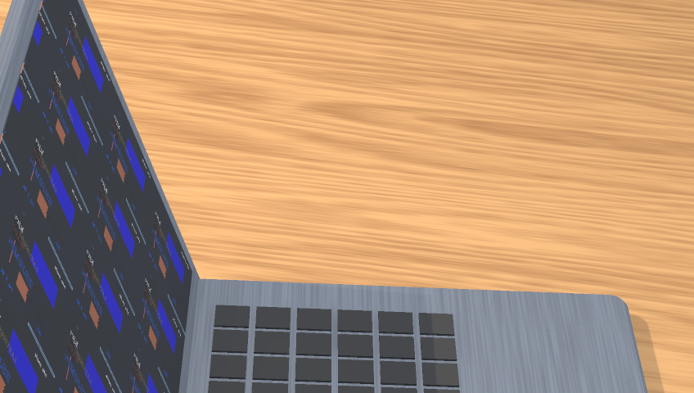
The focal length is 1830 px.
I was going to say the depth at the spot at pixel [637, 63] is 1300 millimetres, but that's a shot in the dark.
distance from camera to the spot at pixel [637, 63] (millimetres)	1109
